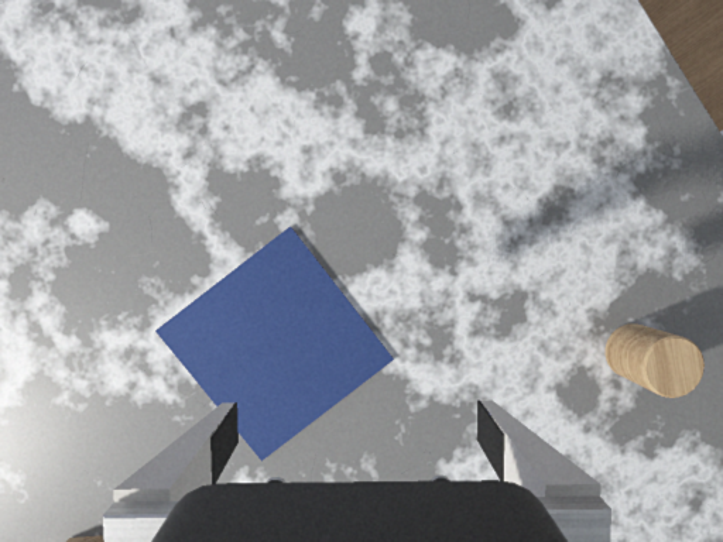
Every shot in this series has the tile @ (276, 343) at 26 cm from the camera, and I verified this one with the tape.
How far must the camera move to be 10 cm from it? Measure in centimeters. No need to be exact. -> 16
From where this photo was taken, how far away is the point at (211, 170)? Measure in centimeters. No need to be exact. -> 26
